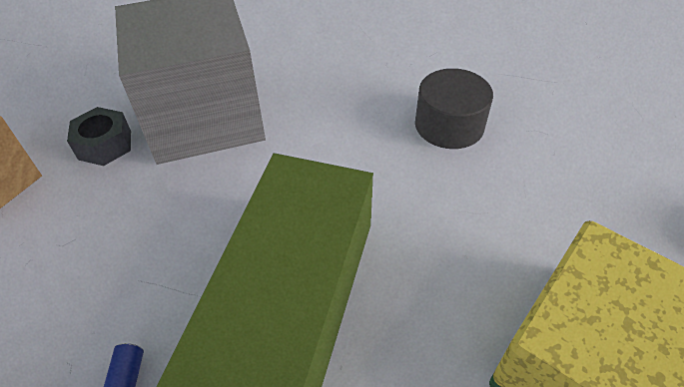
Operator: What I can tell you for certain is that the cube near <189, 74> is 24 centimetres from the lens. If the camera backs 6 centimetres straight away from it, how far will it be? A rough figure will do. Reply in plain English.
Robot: That would be 30 centimetres.
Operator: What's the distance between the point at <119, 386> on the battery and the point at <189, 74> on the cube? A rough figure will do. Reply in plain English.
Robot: The distance from the point at <119, 386> on the battery to the point at <189, 74> on the cube is 13 centimetres.
